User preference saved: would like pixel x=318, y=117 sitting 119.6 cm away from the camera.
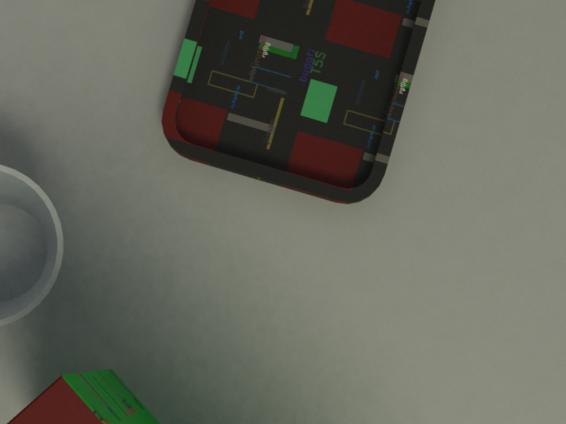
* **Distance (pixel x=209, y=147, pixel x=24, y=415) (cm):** 31.2
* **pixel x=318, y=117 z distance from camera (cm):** 109.7
